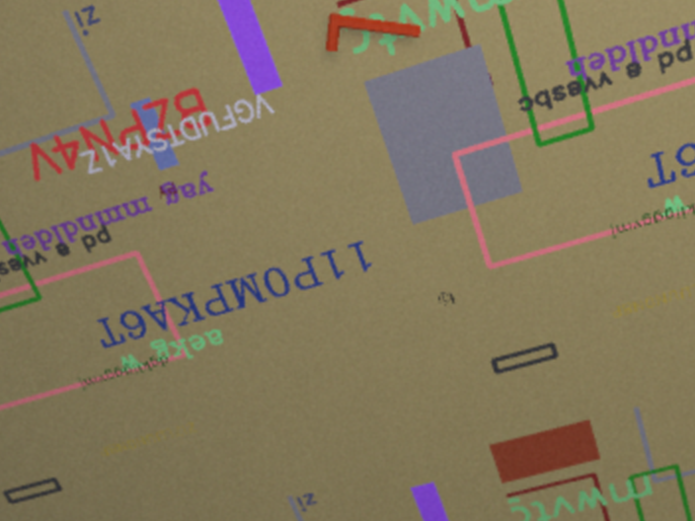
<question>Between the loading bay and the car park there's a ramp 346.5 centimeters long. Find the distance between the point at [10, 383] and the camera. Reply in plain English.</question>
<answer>Roughly 40.2 centimeters from the viewpoint.</answer>
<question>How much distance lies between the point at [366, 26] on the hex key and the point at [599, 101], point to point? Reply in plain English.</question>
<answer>Estimated: 8.9 centimeters.</answer>
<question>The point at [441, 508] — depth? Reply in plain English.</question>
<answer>Around 42.5 centimeters.</answer>
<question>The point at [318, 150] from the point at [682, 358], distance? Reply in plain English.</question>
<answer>Approximately 17.3 centimeters.</answer>
